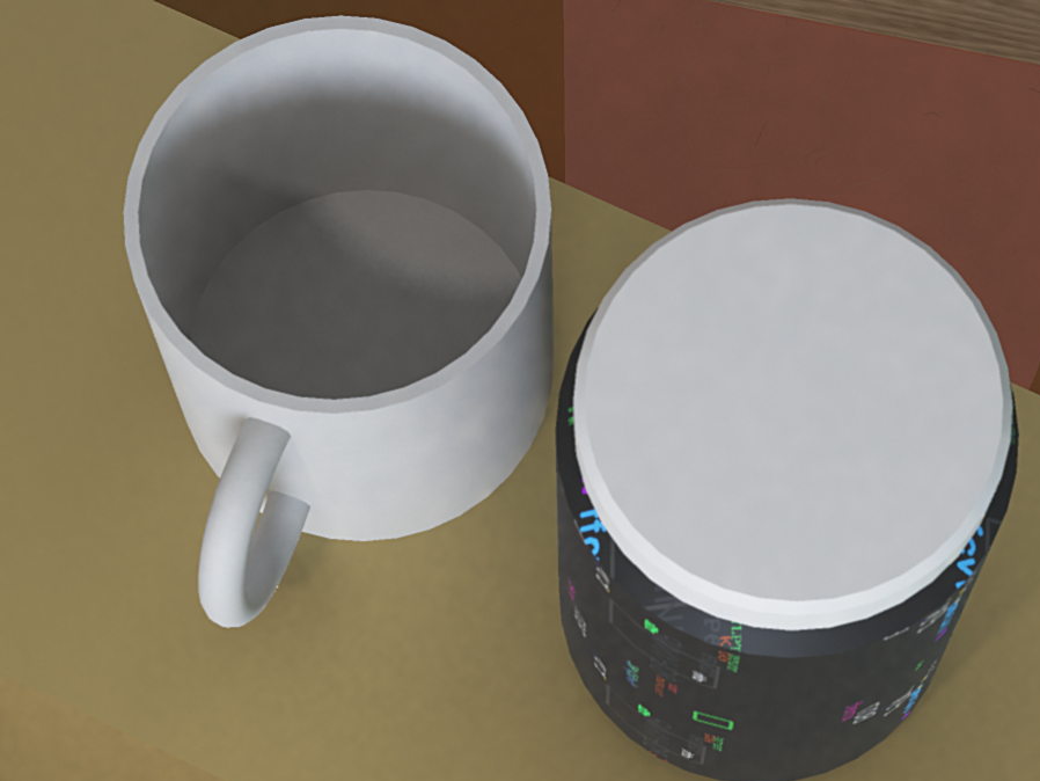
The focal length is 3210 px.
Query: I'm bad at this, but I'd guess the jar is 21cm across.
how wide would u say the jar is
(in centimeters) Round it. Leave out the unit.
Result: 9
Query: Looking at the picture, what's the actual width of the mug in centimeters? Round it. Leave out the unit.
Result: 8
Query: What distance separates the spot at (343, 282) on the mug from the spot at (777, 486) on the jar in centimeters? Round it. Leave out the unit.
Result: 19
